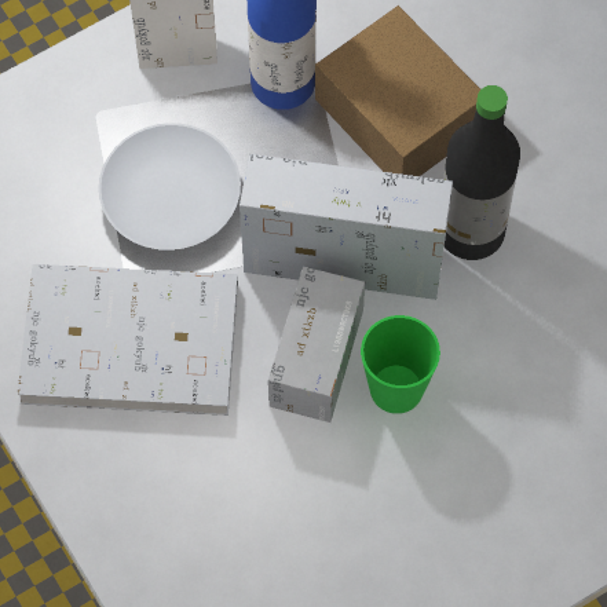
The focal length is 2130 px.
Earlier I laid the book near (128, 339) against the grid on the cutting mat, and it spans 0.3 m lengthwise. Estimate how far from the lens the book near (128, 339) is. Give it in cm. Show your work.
True size = 30.0 cm (from the question)
Opposite edges: (26, 333), (233, 344)
Size in pixels = √((233 − 26)² + (344 − 333)²) = 207 px
Depth = focal length × true size ÷ size in pixels = 2130 × 30.0 ÷ 207 = 308.7 cm
